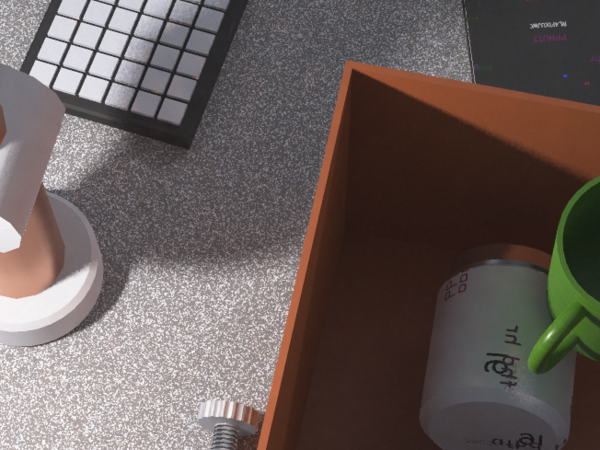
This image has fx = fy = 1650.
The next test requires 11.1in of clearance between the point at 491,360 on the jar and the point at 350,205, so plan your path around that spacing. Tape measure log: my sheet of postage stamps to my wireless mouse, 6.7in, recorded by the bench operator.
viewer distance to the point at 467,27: 45.4in
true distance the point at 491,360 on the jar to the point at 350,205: 7.5in
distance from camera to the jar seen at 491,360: 35.9in
